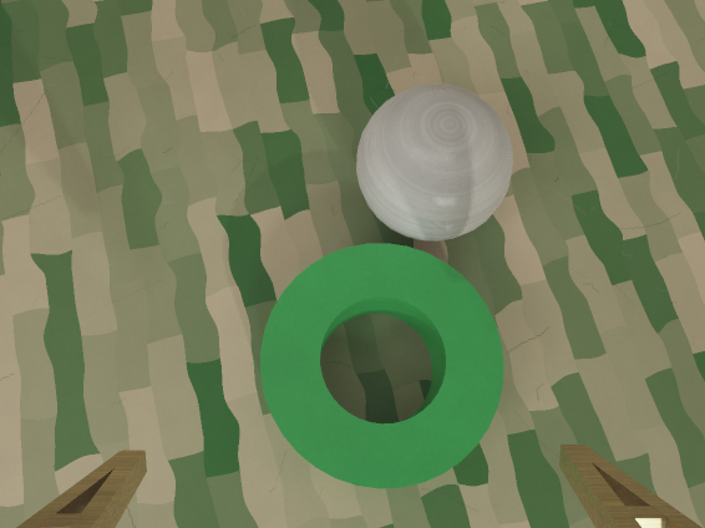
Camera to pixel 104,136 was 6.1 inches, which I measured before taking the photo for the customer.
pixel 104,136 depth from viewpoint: 6.1 inches
